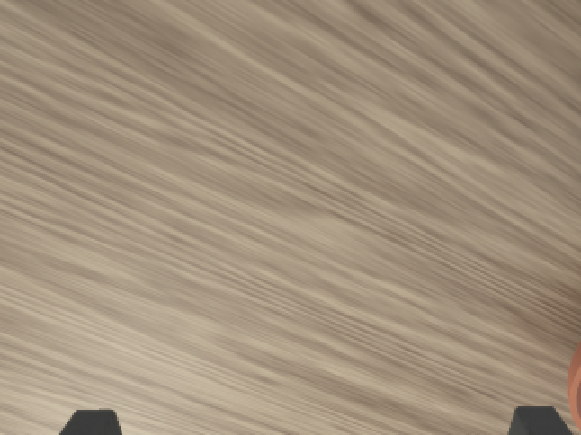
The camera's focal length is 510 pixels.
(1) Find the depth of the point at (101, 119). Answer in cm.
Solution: 19.8
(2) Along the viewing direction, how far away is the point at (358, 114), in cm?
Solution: 19.2
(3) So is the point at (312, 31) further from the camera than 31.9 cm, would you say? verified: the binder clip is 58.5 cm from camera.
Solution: No.
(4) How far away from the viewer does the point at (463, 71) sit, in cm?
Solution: 18.4
